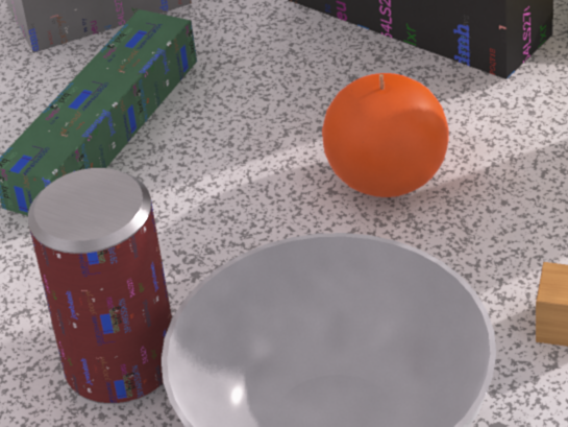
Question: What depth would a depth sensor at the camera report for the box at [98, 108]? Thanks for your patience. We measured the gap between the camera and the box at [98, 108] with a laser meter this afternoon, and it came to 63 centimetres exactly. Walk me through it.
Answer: Distance from the camera ~ 63.0 cm (your figure)
No estimate is needed, so the answer is 63.0 cm.
